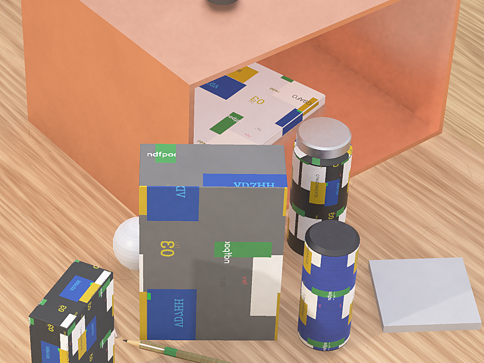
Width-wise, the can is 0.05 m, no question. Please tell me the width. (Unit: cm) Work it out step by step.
True size: about 5.0 cm (from the question)
Answer: 5.0 cm
